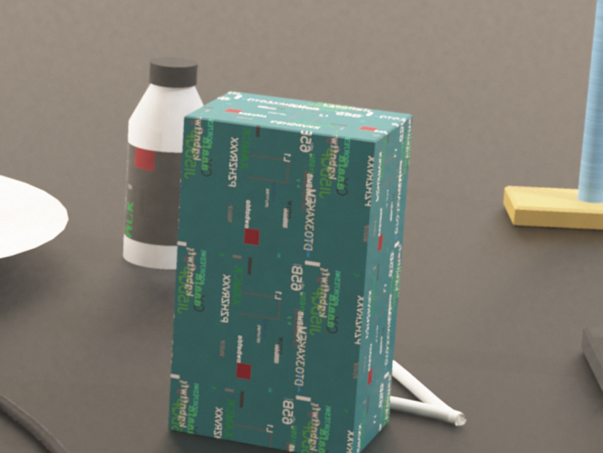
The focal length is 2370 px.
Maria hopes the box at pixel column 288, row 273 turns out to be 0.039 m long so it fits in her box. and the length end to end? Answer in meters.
0.175 m
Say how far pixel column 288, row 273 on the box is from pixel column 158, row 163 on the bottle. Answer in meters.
0.317 m
